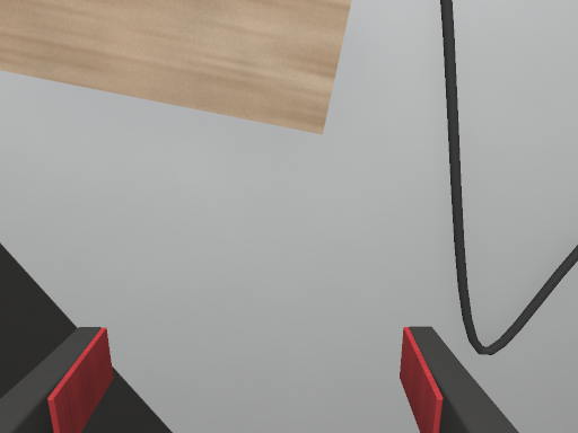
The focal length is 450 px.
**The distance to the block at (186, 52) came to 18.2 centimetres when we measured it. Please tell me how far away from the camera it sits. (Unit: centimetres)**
18.2 centimetres

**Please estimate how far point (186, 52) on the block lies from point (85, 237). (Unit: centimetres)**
14.2 centimetres

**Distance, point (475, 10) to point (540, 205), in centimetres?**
11.6 centimetres

